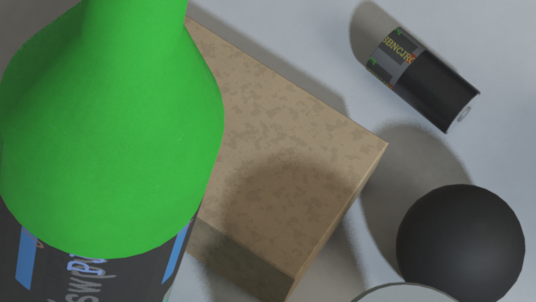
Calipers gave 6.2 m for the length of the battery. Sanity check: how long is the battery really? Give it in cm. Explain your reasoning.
6.2 m can't be right, so I'll go by the picture.
Depth ≈ 77.1 cm
Edges: (379, 44), (465, 115)
Apparent size = √((465 - 379)² + (115 - 44)²) = 112 px
Focal length ≈ 1640 px
Actual size = depth · apparent size / focal length = 77.1 · 112 / 1640 = 5.3 cm
